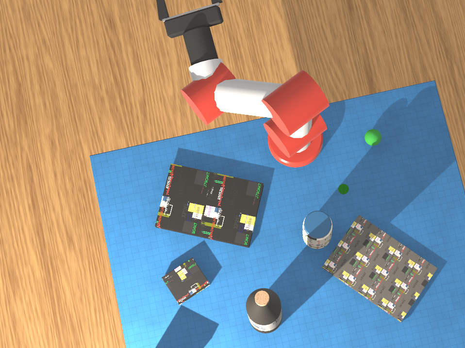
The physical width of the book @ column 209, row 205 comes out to 16 cm.
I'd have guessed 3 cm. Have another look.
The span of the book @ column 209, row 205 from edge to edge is 16 cm.
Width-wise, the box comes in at 8 cm.
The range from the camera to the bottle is 267 cm.
